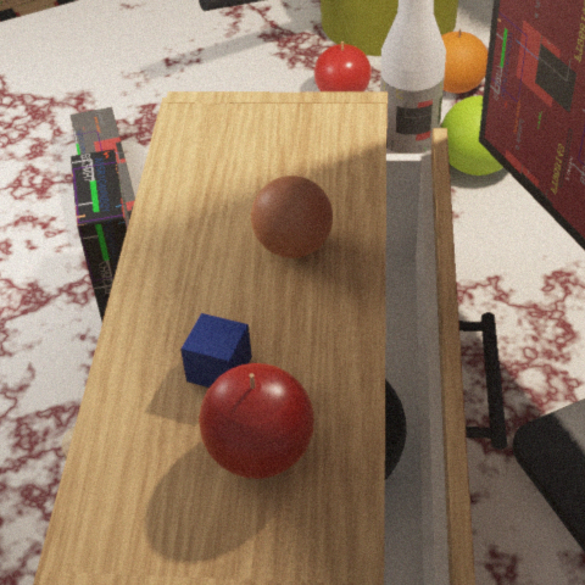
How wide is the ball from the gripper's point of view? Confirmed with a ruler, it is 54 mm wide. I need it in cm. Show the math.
True size ≈ 5.4 cm (your figure)
Answer: 5.4 cm
